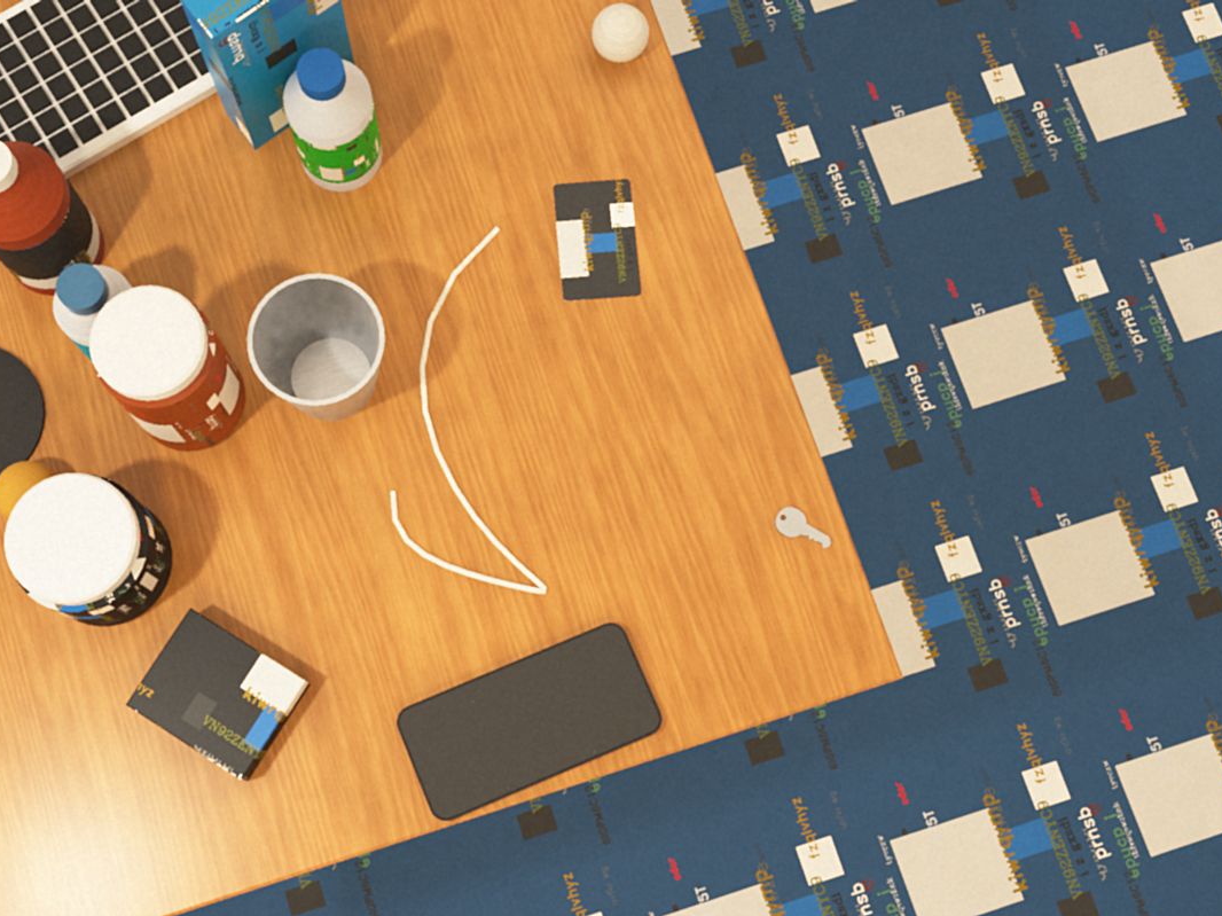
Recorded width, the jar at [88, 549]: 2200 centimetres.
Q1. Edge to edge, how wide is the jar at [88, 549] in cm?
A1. 2200 centimetres can't be right. It looks like about 11.2 centimetres.

